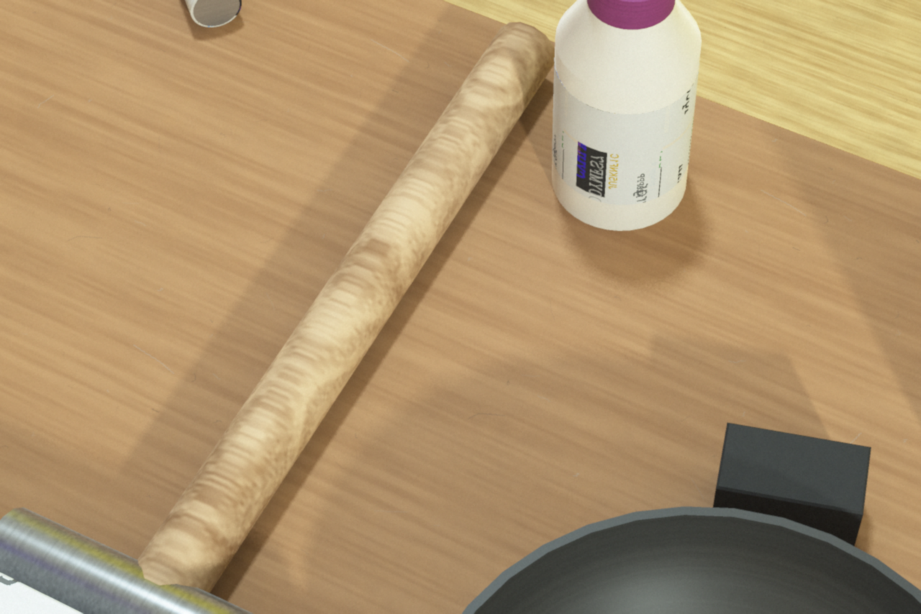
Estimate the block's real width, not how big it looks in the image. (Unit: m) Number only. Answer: 0.027
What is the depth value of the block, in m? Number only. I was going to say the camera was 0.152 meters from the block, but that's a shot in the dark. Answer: 0.637
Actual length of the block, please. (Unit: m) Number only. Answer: 0.046
